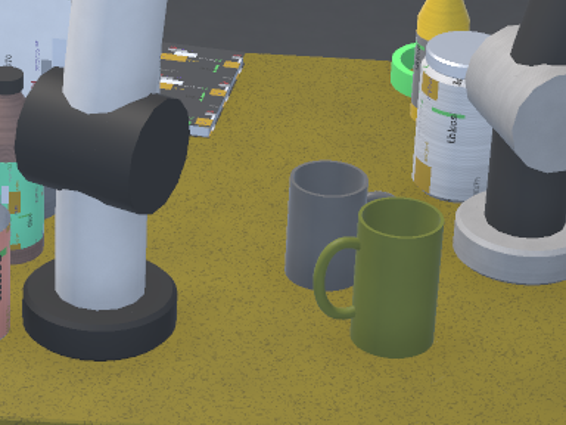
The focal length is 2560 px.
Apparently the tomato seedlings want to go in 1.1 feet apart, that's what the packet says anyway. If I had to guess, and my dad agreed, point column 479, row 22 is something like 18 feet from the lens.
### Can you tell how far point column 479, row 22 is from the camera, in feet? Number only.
14.9

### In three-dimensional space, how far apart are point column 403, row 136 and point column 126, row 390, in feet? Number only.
1.7

